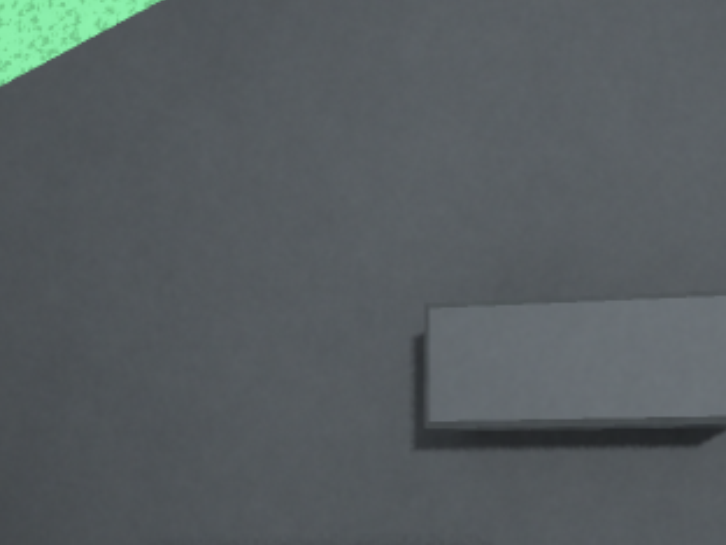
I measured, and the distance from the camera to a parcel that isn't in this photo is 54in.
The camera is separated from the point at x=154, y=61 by 9in.
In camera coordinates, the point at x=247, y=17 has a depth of 9in.
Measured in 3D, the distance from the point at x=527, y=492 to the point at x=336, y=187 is 3in.
